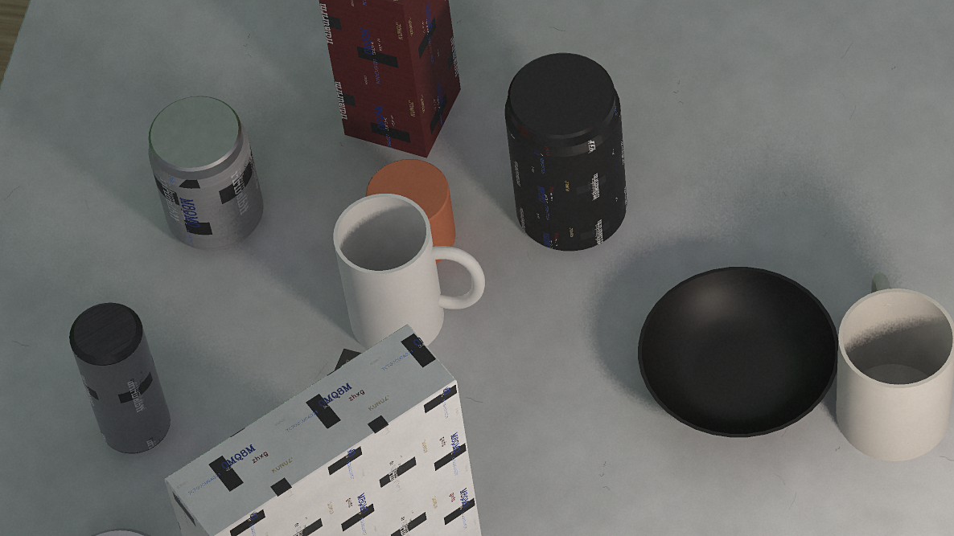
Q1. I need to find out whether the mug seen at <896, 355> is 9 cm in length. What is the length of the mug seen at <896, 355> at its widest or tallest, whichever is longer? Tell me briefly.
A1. Approximately 13 cm.

